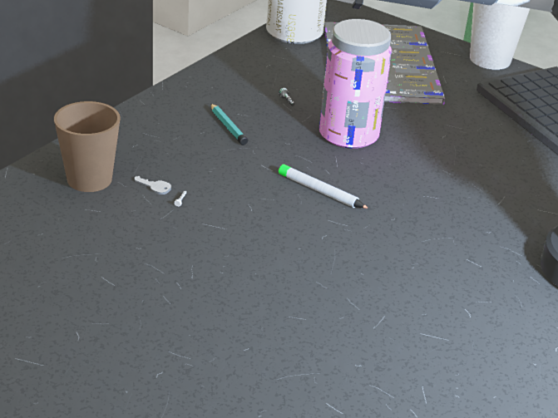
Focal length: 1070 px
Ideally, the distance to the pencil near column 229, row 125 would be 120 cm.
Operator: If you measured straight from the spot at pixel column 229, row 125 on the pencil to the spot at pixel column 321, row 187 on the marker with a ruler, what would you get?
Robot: Looks like 15.7 cm.
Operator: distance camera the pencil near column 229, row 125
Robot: 125.8 cm, roughly.
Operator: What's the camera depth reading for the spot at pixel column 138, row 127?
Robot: The camera is 125.7 cm from the spot at pixel column 138, row 127.
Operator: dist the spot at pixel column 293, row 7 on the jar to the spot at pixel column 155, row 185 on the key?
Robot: The distance is about 38.8 cm.
